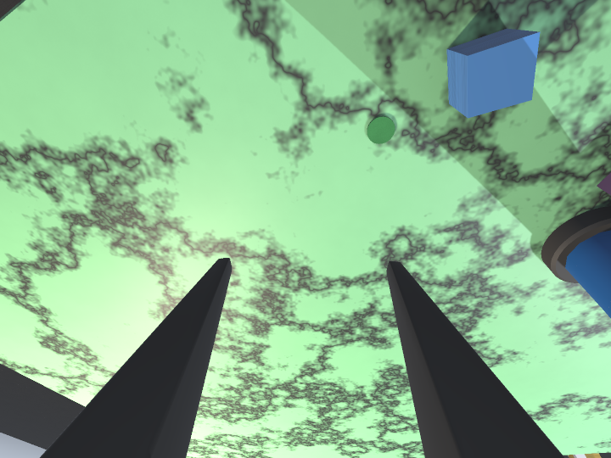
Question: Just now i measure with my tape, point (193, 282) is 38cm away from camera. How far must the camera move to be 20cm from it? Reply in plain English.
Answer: That comes to 18cm.

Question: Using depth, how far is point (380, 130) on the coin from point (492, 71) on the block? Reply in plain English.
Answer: It comes to 8.4cm.

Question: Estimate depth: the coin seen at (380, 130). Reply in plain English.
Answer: The camera is 24.5cm from the coin seen at (380, 130).

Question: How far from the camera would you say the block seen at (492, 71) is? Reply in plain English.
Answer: The depth is 18.3cm.

